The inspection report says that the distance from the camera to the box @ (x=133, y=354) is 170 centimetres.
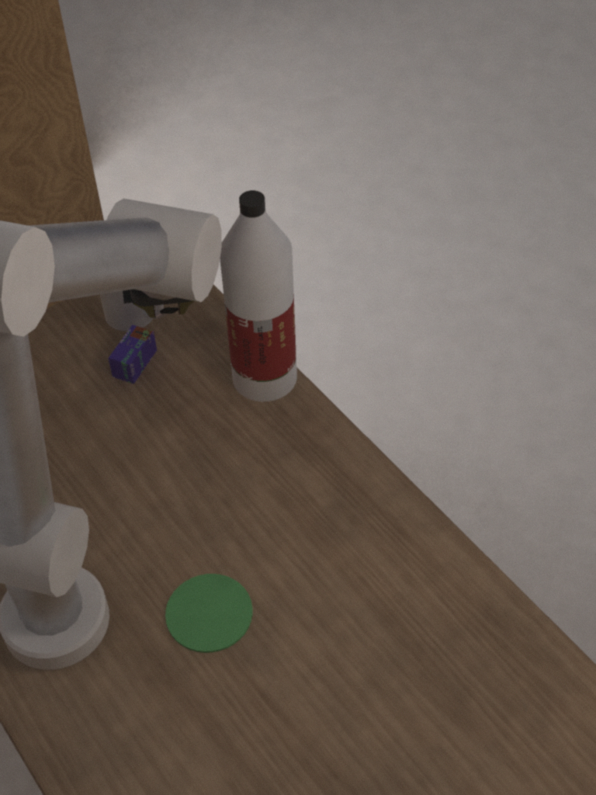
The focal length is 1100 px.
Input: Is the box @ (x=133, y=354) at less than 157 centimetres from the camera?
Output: no
